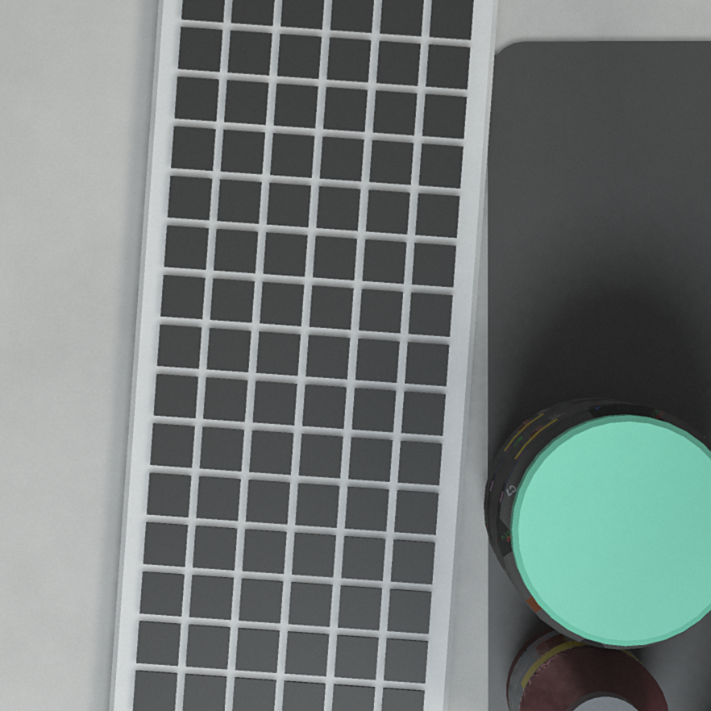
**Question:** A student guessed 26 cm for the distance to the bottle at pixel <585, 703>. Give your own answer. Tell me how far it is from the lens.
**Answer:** 85.2 cm

